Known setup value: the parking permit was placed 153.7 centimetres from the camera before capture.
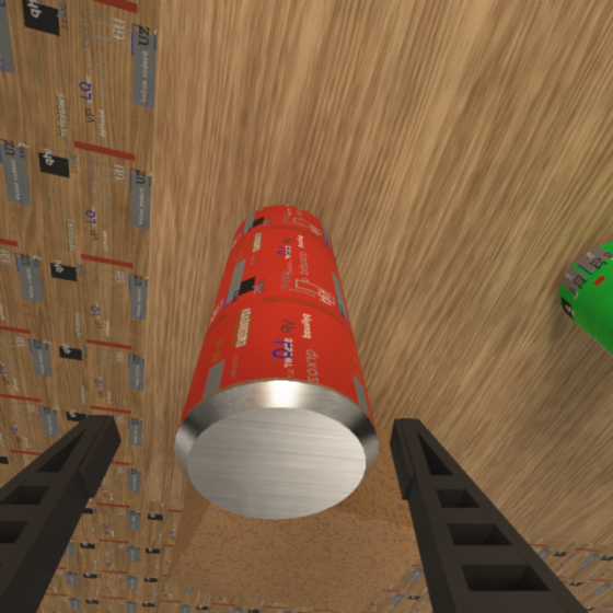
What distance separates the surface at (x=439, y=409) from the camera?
Approx. 28.5 centimetres.
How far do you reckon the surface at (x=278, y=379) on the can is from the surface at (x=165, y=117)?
Approx. 14.4 centimetres.
